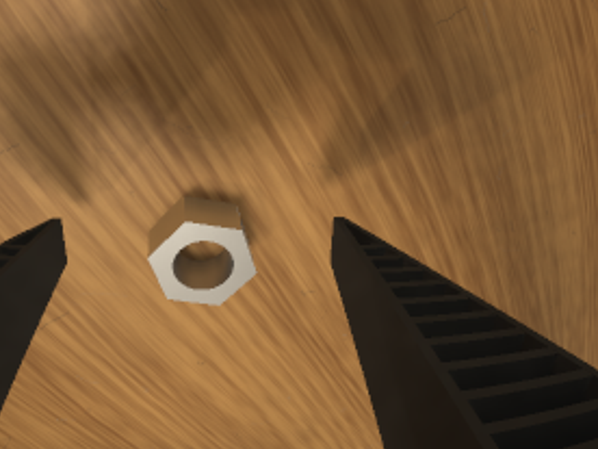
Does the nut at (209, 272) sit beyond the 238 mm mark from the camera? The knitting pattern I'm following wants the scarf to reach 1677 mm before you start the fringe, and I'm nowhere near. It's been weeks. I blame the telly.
no

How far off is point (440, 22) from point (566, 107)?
73 mm

